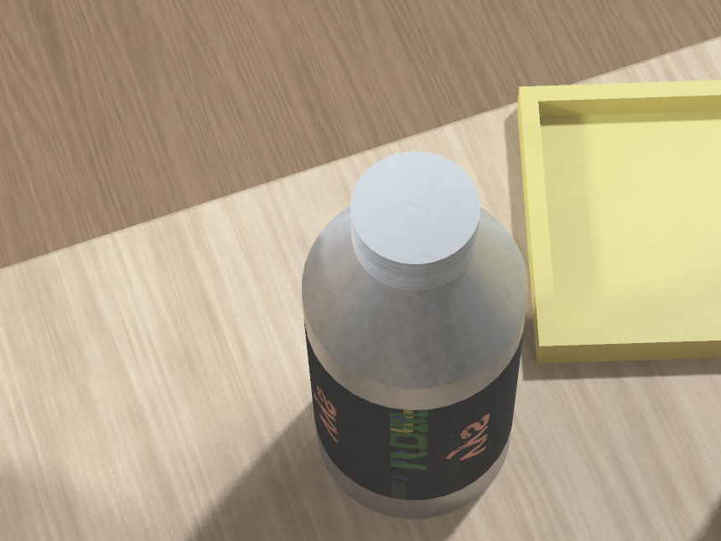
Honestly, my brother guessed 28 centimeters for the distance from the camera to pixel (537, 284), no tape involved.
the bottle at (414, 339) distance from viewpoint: 45 centimeters
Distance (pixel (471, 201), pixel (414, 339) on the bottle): 4 centimeters
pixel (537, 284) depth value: 56 centimeters
